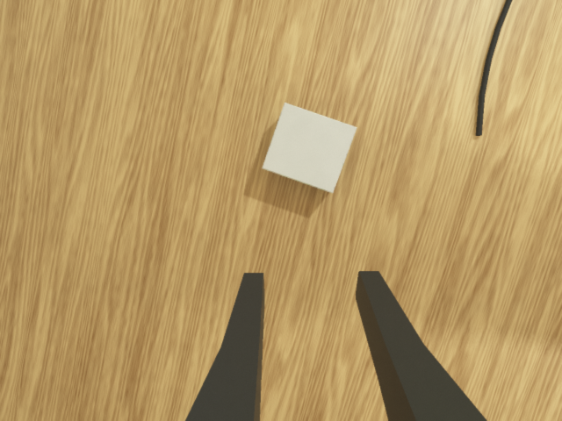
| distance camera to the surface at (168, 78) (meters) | 0.295 |
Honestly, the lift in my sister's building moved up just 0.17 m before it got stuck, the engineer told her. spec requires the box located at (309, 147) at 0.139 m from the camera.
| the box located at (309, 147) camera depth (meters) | 0.262 |
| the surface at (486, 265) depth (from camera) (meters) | 0.29 |
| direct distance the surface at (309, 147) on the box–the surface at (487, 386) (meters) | 0.269 |
